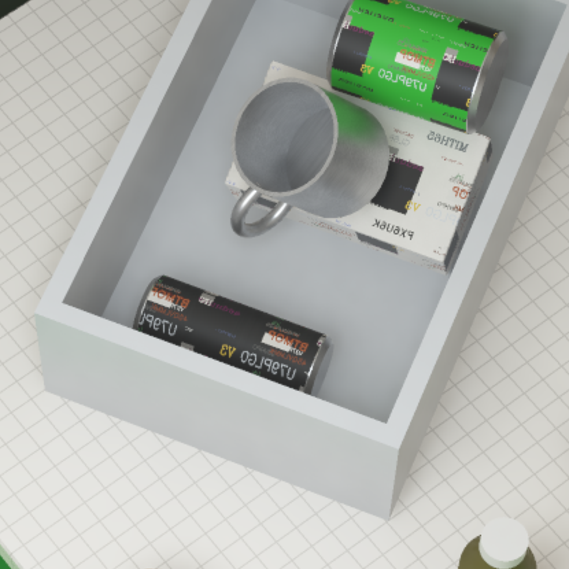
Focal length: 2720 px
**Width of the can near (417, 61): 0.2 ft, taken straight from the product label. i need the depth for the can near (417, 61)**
5.2 ft.

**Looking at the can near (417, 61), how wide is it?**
0.2 ft, as you mentioned.

